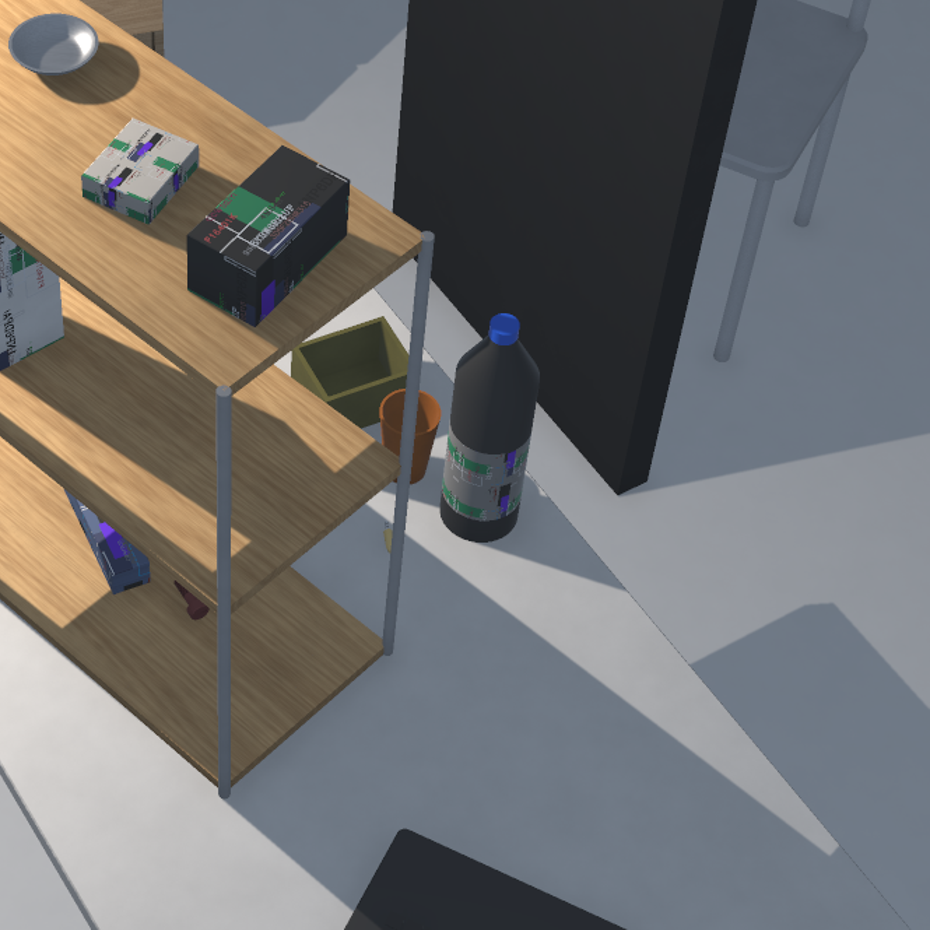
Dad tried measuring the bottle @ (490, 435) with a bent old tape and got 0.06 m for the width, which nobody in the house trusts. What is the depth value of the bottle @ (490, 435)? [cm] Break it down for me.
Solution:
Physical size: about 8.5 cm
Endpoints: (450, 421), (530, 434)
Size in pixels = sqrt((530 - 450)^2 + (434 - 421)^2) = 81 px
Focal length: about 2280 px
Depth = focal length * physical size / size in pixels = 2280 * 8.5 / 81 = 239.3 cm
